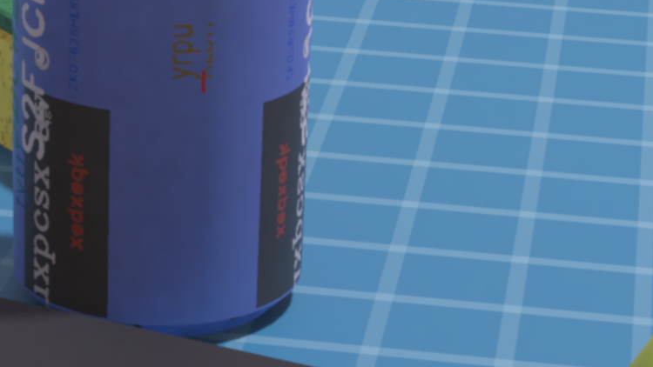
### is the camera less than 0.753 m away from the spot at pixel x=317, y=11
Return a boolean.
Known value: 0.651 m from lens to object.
true

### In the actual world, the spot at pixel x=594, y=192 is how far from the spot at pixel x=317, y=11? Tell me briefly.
Straight line: 0.133 m.

